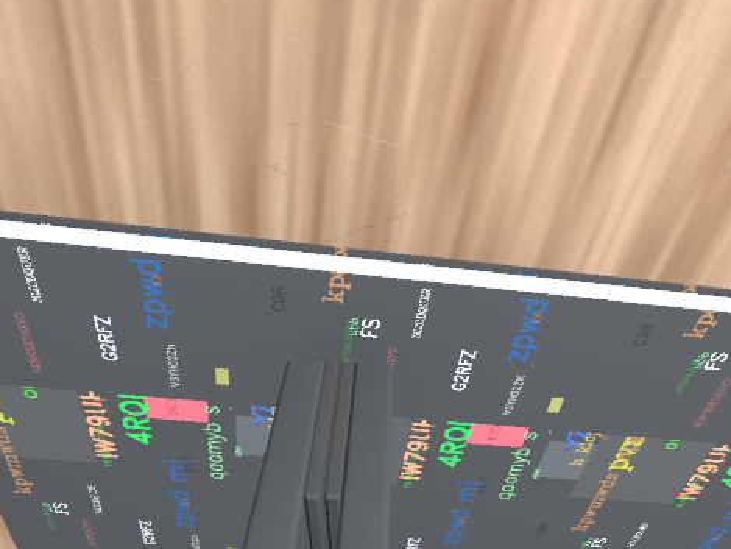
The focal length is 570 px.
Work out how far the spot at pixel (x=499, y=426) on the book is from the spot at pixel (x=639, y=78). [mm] That's roughly 78 millimeters.
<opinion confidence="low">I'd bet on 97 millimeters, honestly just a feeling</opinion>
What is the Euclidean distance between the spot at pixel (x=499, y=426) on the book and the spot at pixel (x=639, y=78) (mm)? Approximately 78 millimeters.
